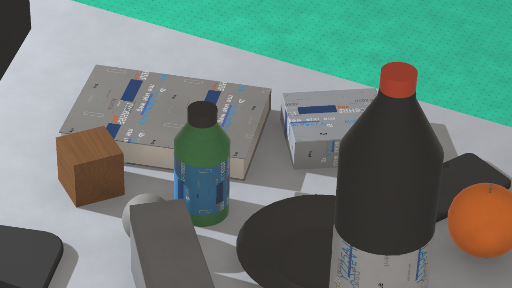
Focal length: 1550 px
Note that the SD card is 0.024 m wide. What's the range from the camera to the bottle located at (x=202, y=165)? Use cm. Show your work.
Actual size ≈ 5.6 cm
Endpoints: (174, 163), (229, 163)
Size in the image = 229 - 174 = 55 px
Depth = focal length * actual size / size in the image = 1550 * 5.6 / 55 = 157.8 cm
